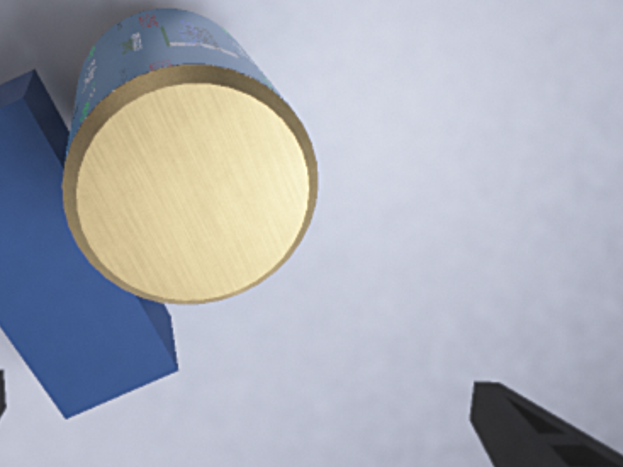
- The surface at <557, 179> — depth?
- Around 36.2 cm.
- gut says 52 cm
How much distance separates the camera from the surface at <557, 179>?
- Estimated at 36.2 cm.
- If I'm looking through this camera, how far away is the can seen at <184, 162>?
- 19.6 cm from the camera.
